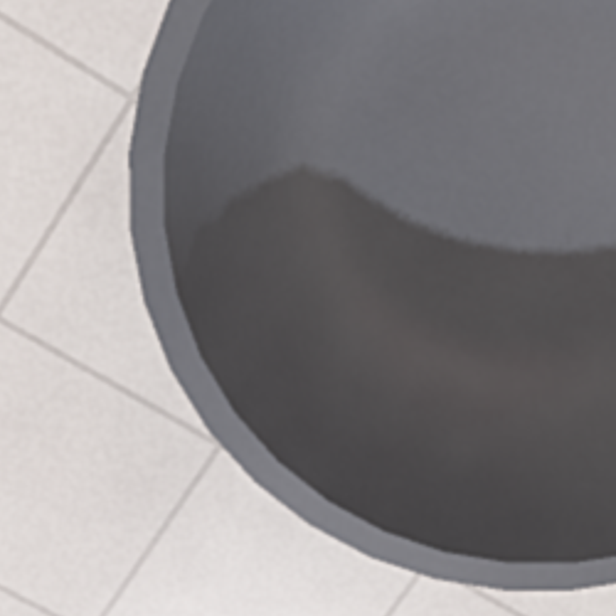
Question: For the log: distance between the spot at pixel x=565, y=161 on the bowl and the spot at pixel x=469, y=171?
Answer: 1 centimetre

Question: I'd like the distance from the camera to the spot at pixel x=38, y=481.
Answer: 12 centimetres

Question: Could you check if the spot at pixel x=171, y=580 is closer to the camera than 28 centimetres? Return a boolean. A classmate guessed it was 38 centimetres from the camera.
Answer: True

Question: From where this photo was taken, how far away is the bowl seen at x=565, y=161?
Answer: 10 centimetres

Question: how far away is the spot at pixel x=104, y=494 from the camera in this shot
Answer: 12 centimetres

